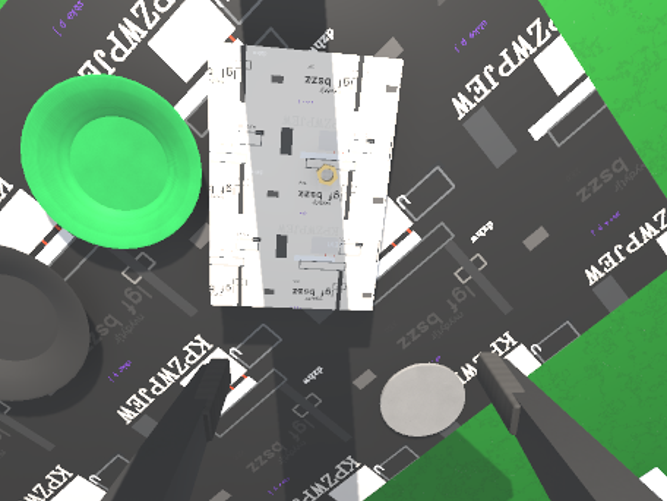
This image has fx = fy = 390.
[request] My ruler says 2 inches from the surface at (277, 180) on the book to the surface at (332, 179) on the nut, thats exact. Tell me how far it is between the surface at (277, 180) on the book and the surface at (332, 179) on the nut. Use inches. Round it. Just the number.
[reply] 2
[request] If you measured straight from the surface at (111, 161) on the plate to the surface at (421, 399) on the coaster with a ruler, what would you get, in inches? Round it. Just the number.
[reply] 17
